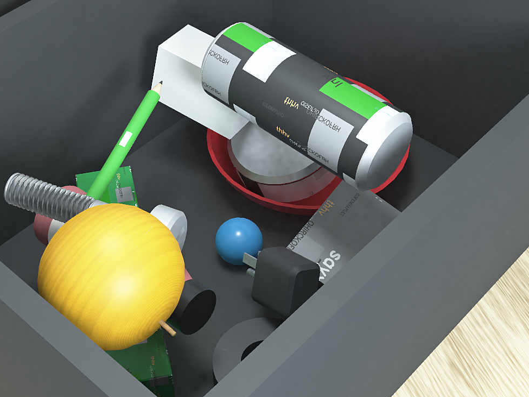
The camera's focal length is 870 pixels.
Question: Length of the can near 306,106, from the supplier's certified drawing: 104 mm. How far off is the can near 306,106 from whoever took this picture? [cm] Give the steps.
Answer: Real size = 10.4 cm (from the question)
Edge pixels: (206, 51), (400, 161)
Size in the image = sqrt((400 - 206)**2 + (161 - 51)**2) = 223 px
Depth = focal length * real size / size in the image = 870 * 10.4 / 223 = 40.6 cm
